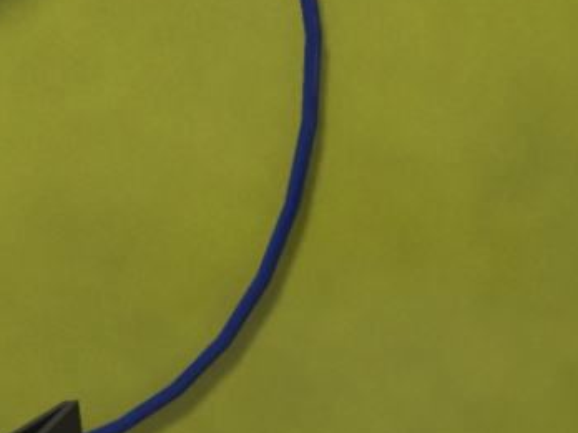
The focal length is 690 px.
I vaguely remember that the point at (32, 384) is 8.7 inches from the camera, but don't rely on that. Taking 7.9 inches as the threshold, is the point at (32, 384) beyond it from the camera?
nope
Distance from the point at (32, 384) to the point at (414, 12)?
5 inches
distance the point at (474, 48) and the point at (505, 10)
0.4 inches
